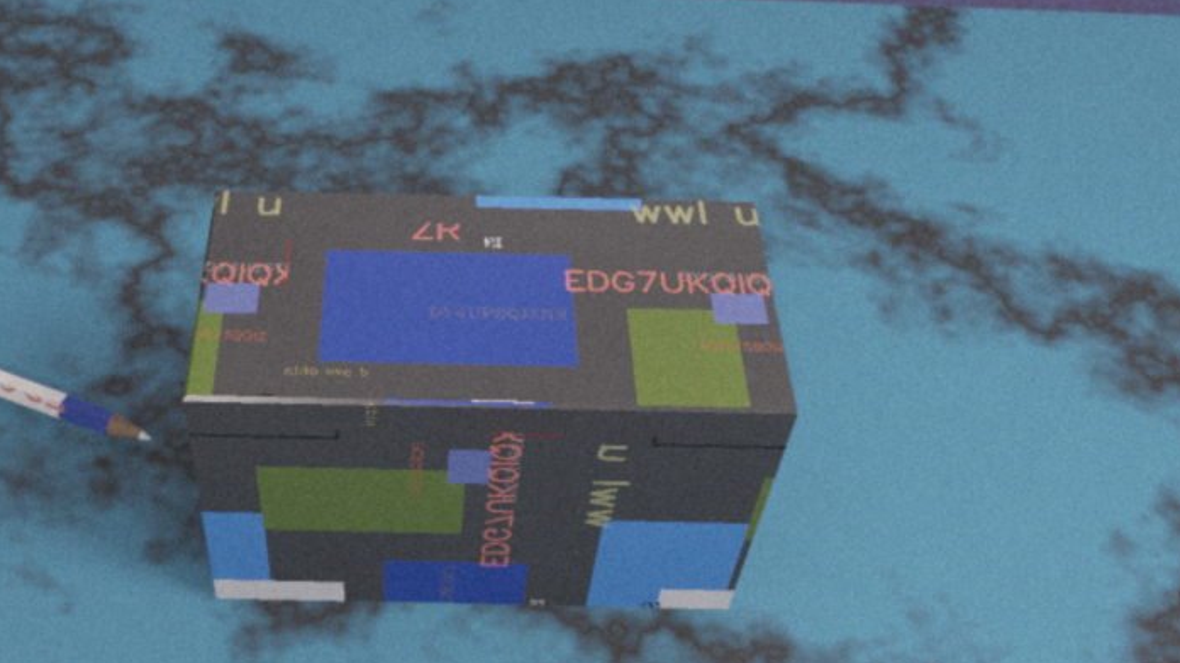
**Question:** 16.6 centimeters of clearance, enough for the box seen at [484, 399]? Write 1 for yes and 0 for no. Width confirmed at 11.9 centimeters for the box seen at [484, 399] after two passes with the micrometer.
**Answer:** 1

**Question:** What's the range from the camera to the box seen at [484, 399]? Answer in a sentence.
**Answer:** The depth is 26.8 centimeters.

